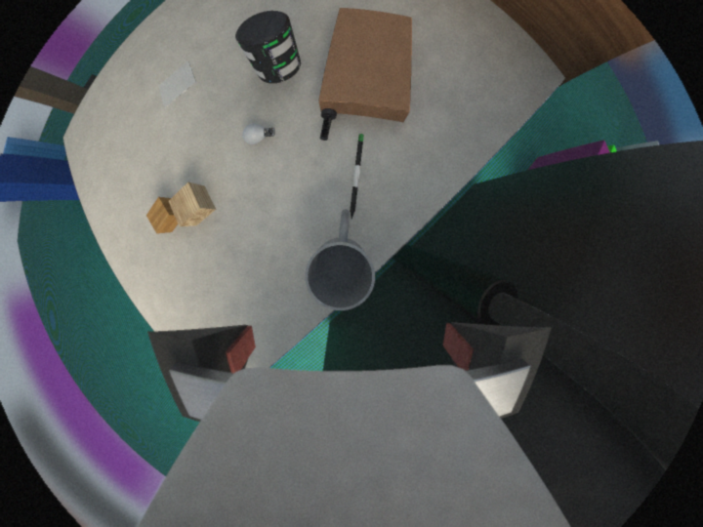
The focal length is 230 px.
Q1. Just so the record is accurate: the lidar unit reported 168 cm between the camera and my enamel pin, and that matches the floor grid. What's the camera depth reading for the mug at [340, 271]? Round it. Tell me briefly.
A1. About 33 cm.

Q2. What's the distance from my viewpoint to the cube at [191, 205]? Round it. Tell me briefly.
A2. 27 cm, roughly.

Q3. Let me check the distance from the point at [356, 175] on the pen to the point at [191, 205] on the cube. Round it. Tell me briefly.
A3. About 24 cm apart.

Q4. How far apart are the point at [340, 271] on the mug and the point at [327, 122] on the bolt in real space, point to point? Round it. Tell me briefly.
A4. 21 cm

